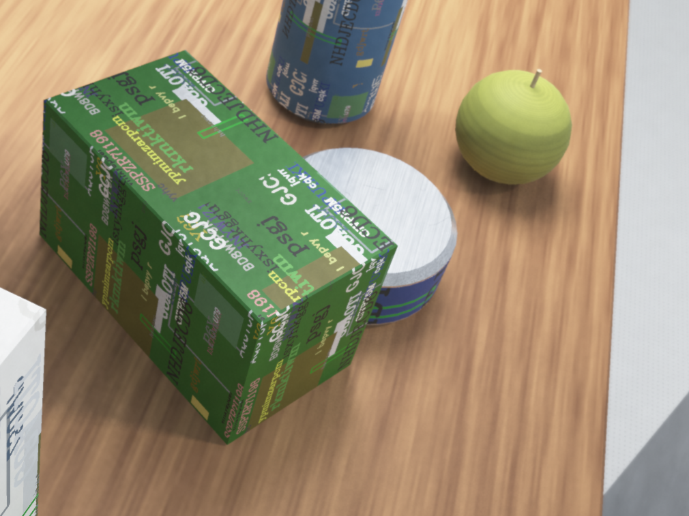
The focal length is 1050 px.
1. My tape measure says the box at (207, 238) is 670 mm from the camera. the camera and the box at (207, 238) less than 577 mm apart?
no
